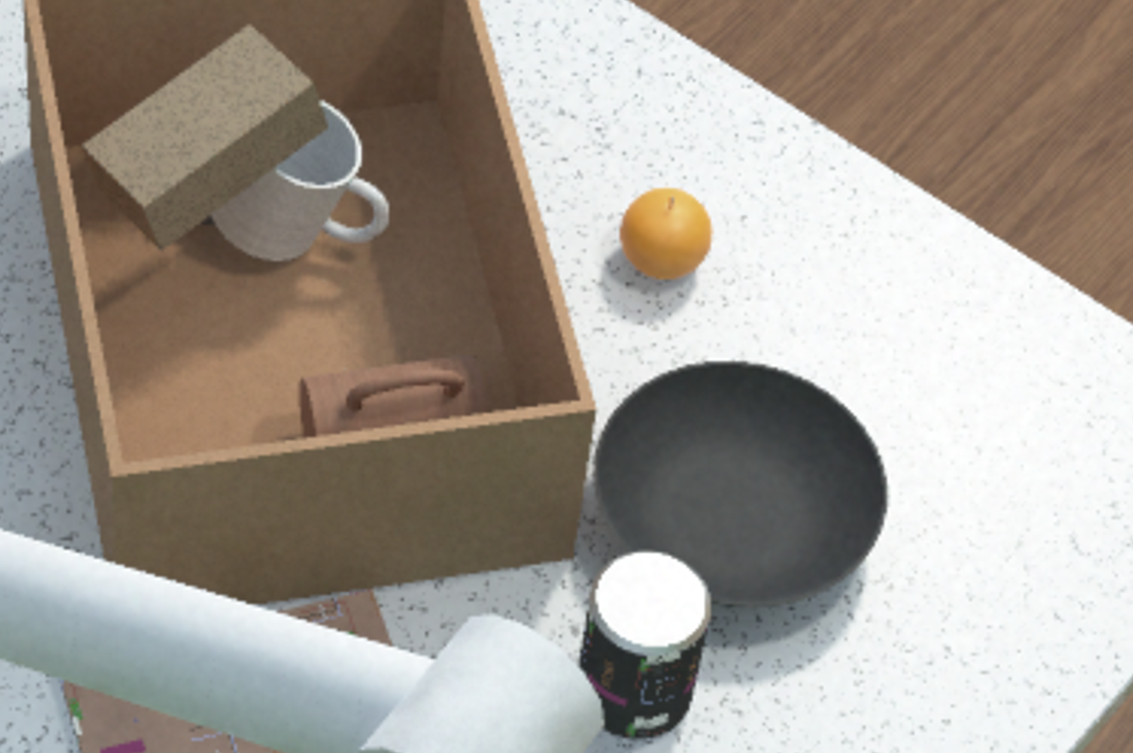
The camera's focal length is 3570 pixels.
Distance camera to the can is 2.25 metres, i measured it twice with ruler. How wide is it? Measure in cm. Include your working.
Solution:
Distance from the camera = 225.0 cm, as given
Edge pixels: (586, 636), (700, 655)
Apparent span = √((700 - 586)² + (655 - 636)²) = 116 px
Actual span = distance from the camera · apparent span / focal length = 225.0 · 116 / 3570 = 7.3 cm
